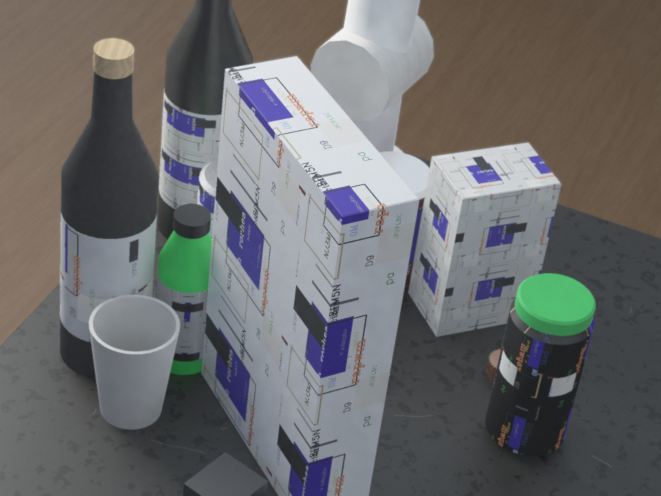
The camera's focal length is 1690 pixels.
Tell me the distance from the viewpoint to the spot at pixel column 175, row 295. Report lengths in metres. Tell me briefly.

Approximately 1.38 m.

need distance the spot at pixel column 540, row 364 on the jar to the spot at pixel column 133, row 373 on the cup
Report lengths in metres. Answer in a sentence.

My estimate is 0.32 m.

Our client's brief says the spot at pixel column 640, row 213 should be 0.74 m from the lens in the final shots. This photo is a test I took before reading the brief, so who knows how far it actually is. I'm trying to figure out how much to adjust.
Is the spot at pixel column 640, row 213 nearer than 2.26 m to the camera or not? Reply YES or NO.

NO

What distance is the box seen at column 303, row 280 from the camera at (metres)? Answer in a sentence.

The depth is 1.2 m.

